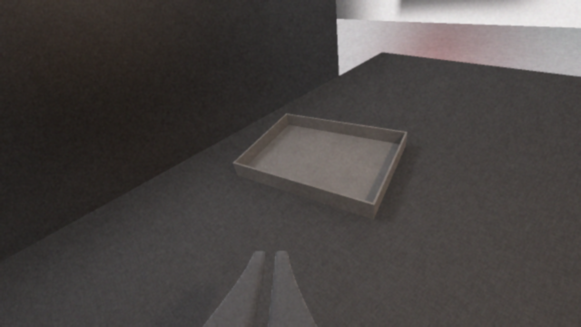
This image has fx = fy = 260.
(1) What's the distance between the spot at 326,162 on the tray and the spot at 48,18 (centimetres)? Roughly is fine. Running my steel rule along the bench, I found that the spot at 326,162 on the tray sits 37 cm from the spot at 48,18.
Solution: 37 cm.
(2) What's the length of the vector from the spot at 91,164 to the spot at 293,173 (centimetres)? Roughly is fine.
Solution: 32 cm.
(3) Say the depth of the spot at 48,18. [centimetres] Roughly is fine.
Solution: 31 cm.
